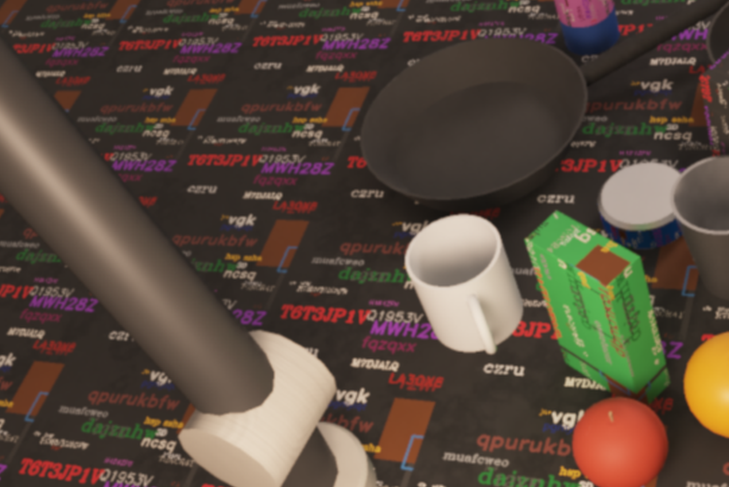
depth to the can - 1158mm
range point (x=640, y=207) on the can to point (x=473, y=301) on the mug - 193mm
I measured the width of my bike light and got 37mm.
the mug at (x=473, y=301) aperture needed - 83mm
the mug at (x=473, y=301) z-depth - 1085mm
